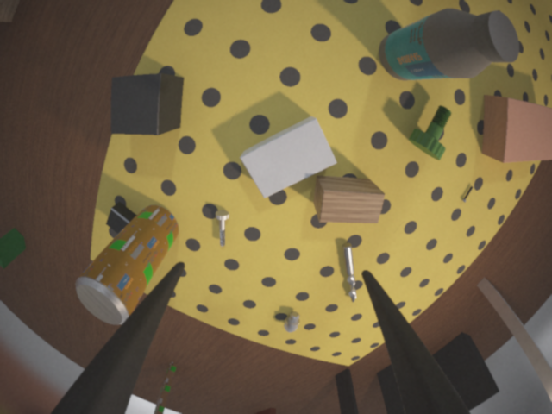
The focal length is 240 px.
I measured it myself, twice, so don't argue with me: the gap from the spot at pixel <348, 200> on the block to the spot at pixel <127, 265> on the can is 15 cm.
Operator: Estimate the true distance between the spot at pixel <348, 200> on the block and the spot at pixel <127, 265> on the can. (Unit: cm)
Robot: 15 cm
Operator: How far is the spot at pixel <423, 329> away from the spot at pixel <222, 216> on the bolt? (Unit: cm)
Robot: 157 cm
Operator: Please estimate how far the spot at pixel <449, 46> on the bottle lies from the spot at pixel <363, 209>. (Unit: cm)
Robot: 12 cm
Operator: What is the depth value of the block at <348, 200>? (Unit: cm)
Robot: 15 cm
